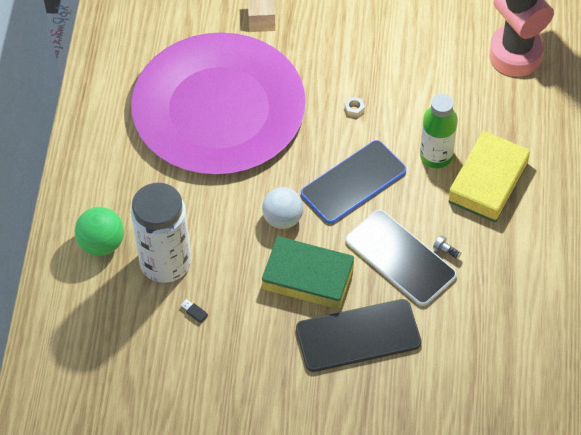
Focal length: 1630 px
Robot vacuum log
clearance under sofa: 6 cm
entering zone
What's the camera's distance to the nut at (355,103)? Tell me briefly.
Somewhere near 235 cm.
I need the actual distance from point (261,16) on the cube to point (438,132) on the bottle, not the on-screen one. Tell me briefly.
35 cm
